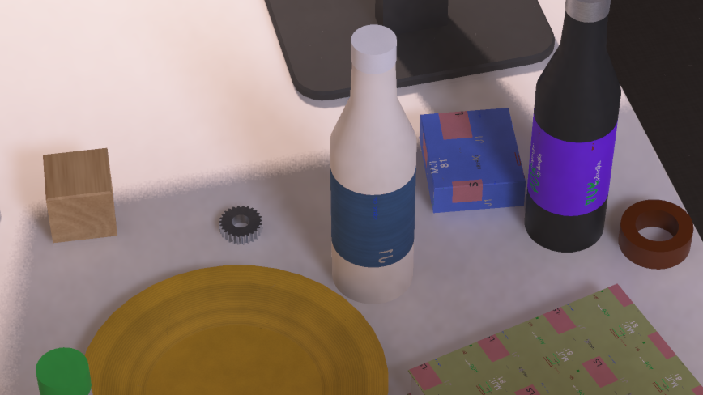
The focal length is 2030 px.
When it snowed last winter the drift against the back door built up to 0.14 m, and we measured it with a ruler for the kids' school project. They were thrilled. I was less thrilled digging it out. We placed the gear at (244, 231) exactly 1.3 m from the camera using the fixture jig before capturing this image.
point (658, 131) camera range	2.38 m
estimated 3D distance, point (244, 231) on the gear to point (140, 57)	0.19 m
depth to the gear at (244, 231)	1.3 m
